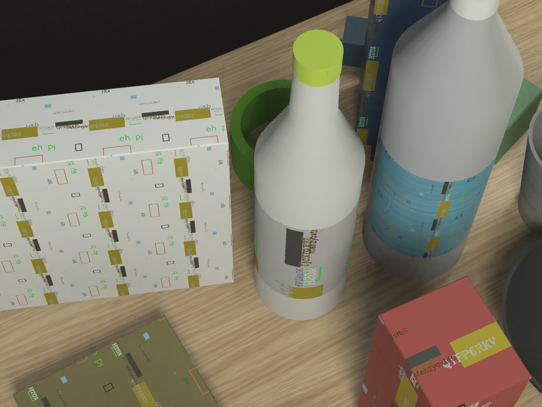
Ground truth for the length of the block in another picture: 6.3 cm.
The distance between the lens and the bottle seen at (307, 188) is 71.2 cm.
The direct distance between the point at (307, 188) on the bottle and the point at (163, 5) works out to 73.9 cm.
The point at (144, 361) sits 82.8 cm from the camera.
